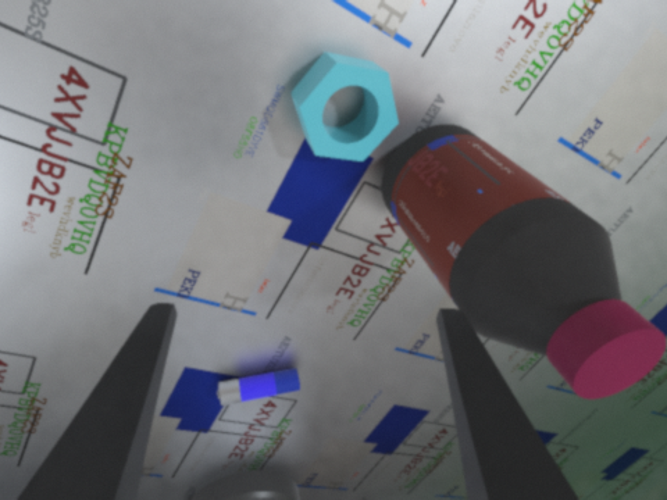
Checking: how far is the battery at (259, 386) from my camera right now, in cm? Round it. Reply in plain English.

In camera coordinates, the battery at (259, 386) has a depth of 29 centimeters.

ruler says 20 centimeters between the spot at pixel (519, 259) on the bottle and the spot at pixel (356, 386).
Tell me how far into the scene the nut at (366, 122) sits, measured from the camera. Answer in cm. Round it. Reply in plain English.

The camera depth at the nut at (366, 122) is 20 centimeters.

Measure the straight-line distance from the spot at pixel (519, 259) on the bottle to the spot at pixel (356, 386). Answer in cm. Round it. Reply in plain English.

The Euclidean distance from the spot at pixel (519, 259) on the bottle to the spot at pixel (356, 386) measures 20 centimeters.

